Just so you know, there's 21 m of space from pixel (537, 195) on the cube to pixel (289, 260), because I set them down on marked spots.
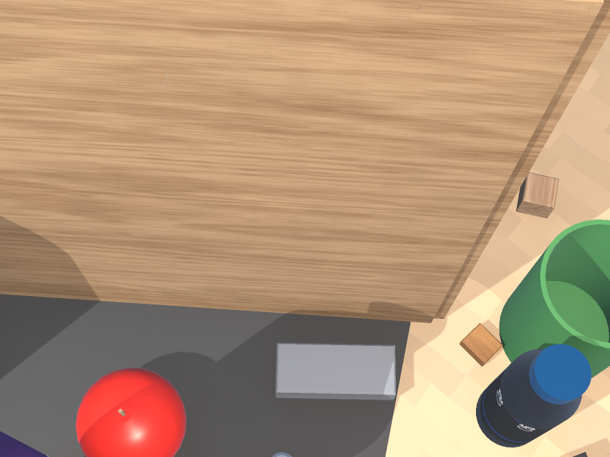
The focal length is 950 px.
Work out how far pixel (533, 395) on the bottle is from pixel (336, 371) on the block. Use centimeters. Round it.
14cm
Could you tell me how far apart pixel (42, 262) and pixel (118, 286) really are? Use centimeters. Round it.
6cm
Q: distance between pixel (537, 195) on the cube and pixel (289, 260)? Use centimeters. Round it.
Roughly 21cm. The 21 m figure must have the wrong number or unit.
